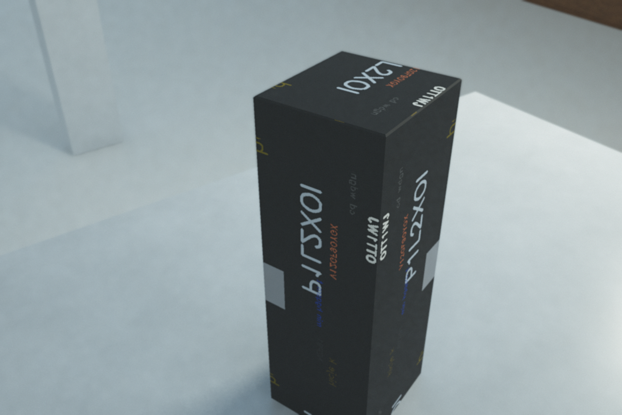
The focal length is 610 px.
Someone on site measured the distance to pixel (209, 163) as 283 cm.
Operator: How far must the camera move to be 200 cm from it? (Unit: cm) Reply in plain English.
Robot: That would be 83 cm.
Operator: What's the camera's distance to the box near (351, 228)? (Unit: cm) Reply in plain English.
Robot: The box near (351, 228) has a depth from the camera of 38 cm.
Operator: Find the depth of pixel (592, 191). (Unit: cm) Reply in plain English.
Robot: Pixel (592, 191) has a depth from the camera of 81.2 cm.
